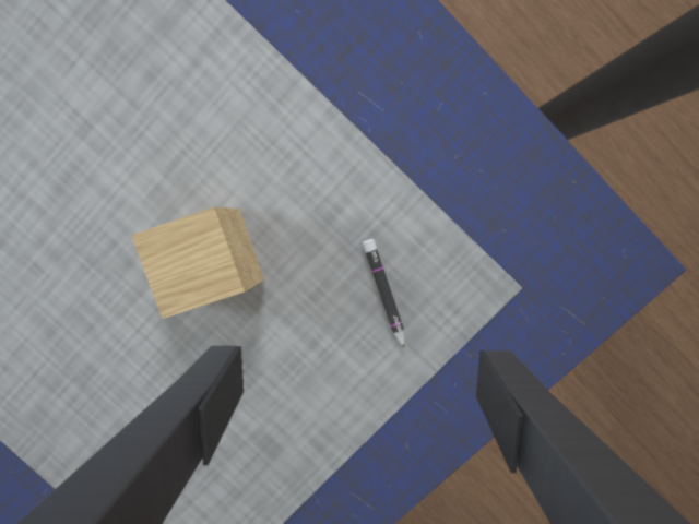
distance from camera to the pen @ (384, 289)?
34.3 cm.

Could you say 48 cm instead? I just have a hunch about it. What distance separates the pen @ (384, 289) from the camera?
34.3 cm.

